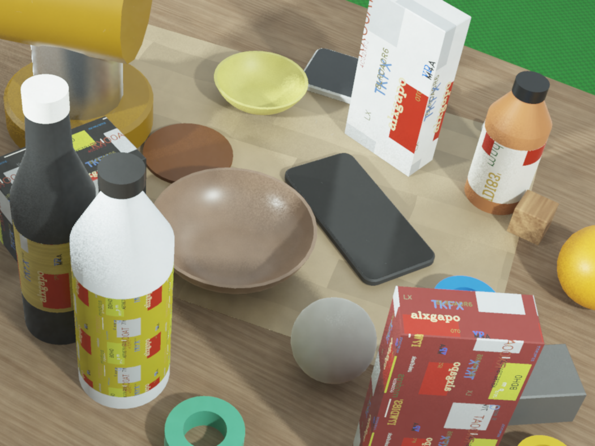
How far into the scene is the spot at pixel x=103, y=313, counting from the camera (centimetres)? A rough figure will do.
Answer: 69 centimetres
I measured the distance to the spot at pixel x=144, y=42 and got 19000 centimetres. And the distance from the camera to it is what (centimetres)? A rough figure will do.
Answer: 19000 centimetres can't be right. It looks like about 109 centimetres.
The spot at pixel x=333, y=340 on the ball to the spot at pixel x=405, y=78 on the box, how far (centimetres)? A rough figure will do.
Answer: 28 centimetres
